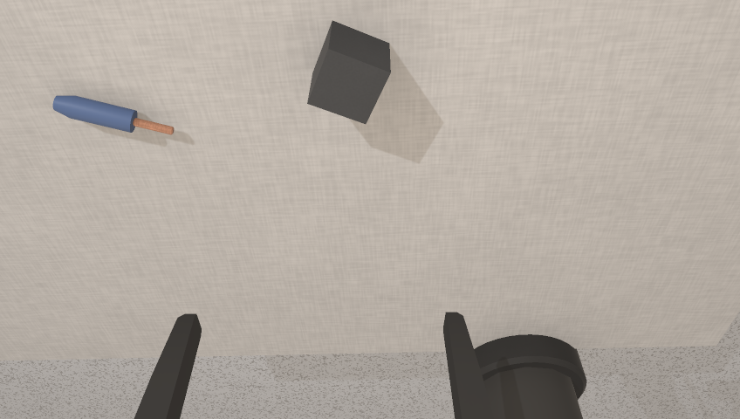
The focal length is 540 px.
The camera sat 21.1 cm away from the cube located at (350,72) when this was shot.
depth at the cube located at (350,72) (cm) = 21.1
